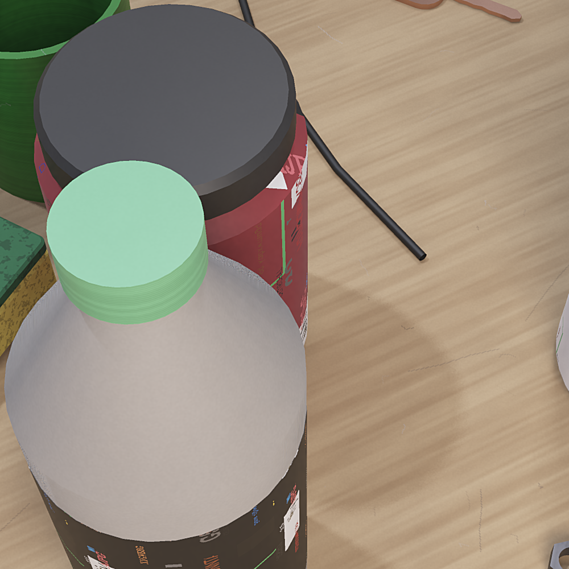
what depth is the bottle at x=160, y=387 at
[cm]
Maybe 25.1 cm.
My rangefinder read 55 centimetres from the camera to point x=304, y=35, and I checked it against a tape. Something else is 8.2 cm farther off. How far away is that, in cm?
That comes to 63.2 cm.
